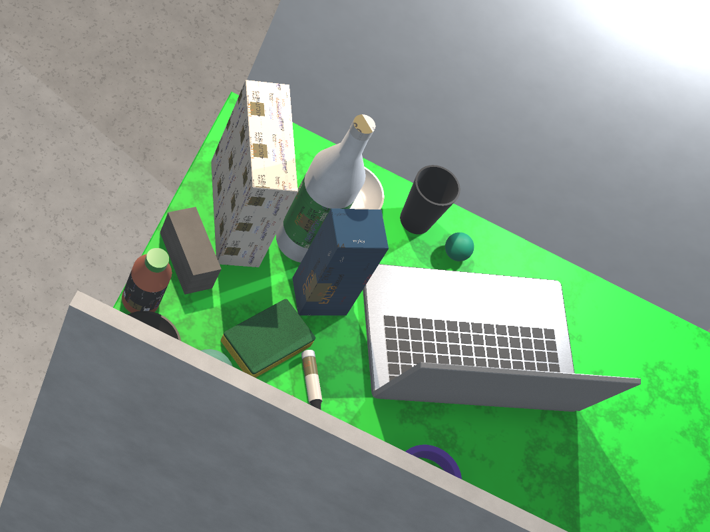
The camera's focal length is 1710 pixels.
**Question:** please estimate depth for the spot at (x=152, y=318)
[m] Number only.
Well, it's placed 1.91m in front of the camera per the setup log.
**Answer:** 1.91

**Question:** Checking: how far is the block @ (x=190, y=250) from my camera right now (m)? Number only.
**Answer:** 1.93

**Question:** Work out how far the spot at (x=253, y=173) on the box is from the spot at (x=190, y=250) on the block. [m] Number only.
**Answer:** 0.14

